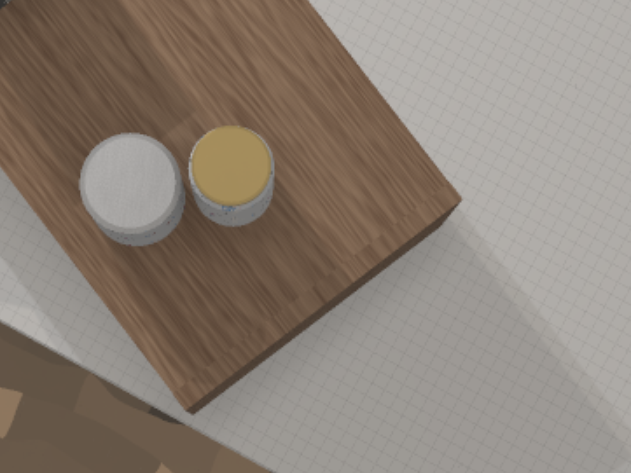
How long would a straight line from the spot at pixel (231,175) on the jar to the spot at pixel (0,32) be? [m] I'd say 0.26 meters.
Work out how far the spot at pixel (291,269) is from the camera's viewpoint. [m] 1.82 meters or so.
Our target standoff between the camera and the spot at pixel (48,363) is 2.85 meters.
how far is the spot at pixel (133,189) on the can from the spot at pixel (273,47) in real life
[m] They're about 0.19 meters apart.
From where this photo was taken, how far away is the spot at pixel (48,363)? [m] The depth is 2.92 meters.
